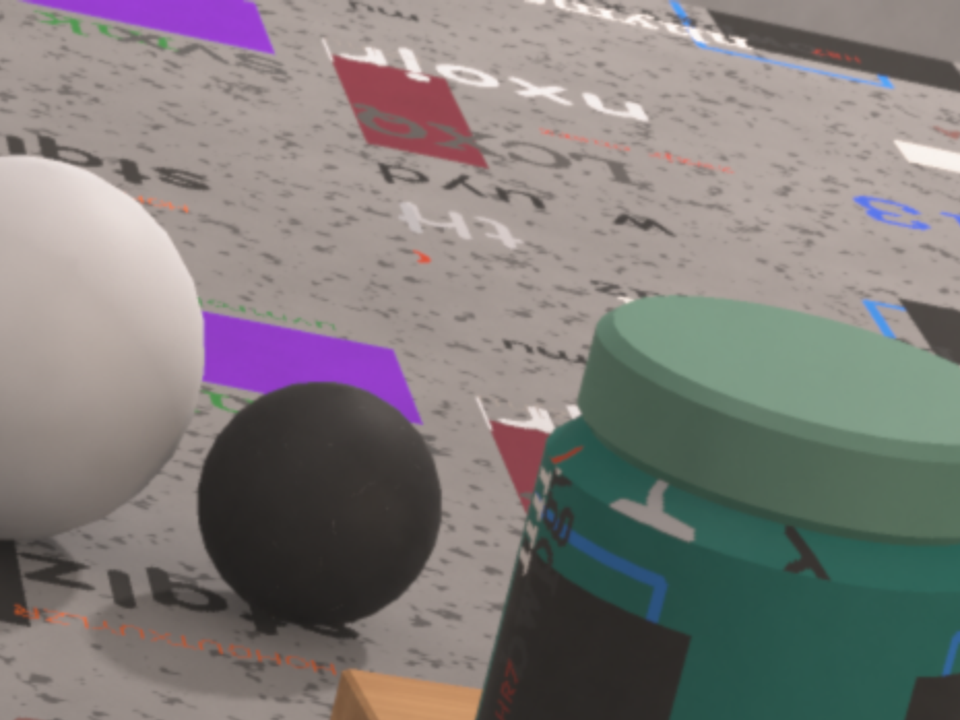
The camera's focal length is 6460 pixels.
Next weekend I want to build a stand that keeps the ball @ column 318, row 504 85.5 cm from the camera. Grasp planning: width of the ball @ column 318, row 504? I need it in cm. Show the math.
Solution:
Depth: about 111.6 cm
Opposite edges: (199, 504), (440, 504)
Size in the image = 440 - 199 = 241 px
Physical size = depth * size in the image / focal length = 111.6 * 241 / 6460 = 4.2 cm
